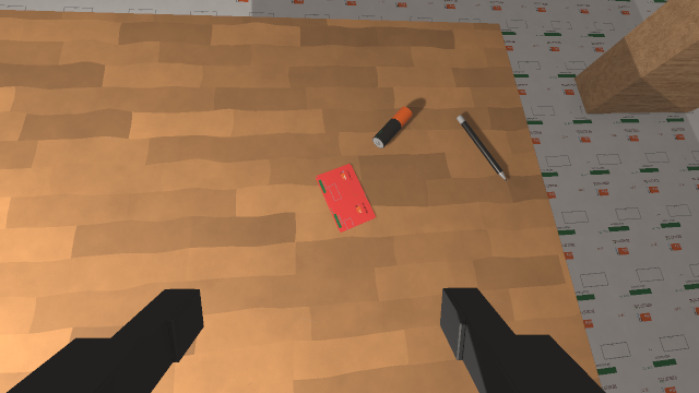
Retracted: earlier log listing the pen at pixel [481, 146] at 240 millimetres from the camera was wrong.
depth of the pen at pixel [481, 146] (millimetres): 465
